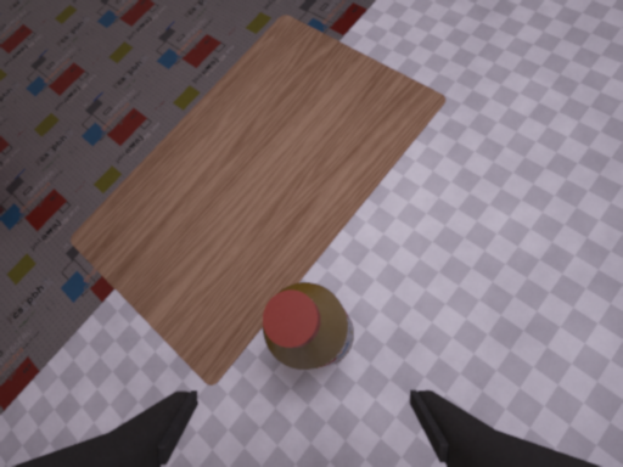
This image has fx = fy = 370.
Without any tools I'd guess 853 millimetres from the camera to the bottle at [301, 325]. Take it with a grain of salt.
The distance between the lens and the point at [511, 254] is 322 millimetres.
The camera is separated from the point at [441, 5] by 419 millimetres.
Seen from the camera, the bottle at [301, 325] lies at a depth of 194 millimetres.
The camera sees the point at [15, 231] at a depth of 1177 millimetres.
